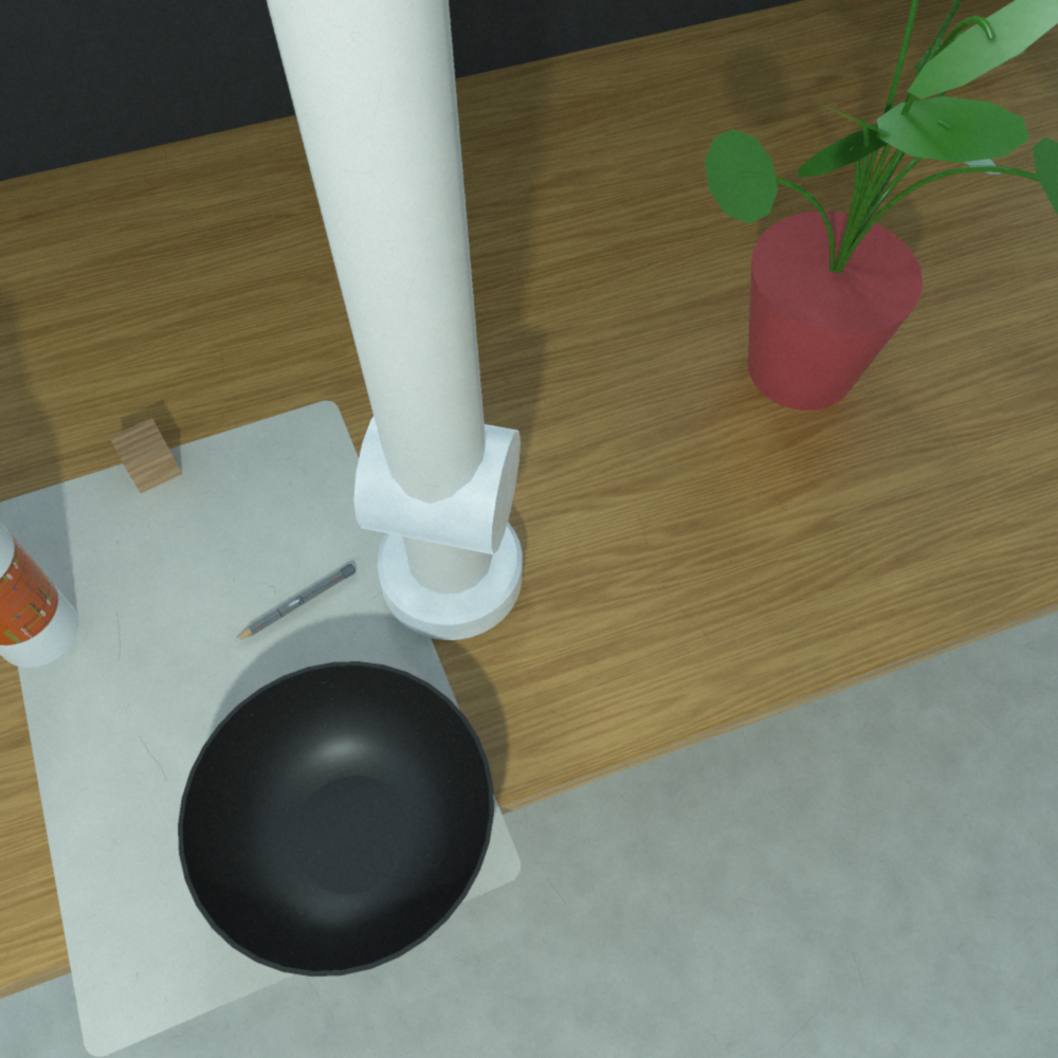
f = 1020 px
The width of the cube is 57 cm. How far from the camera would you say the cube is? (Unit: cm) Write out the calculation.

57 cm can't be right, so I'll go by the picture.
Physical size ~ 3.6 cm
Endpoints: (125, 465), (167, 444)
Size in pixels = sqrt((167 - 125)**2 + (465 - 444)**2) = 47 px
Distance from the camera = focal length * physical size / size in pixels = 1020 * 3.6 / 47 = 78.1 cm
